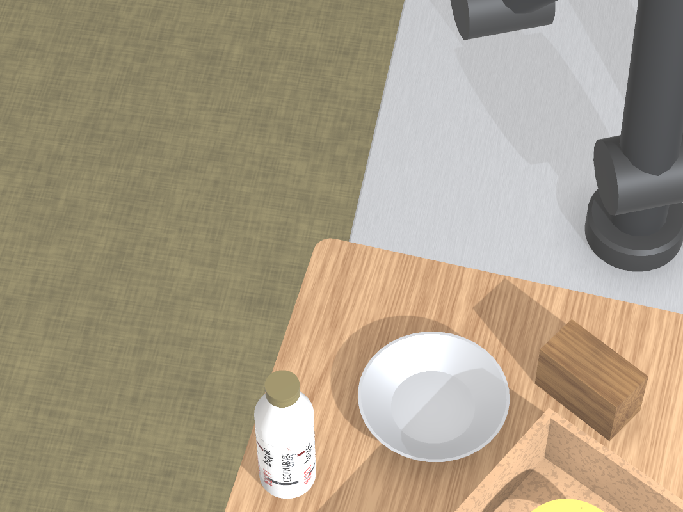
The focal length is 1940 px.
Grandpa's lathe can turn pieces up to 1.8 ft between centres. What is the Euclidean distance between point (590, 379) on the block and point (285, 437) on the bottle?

1 ft

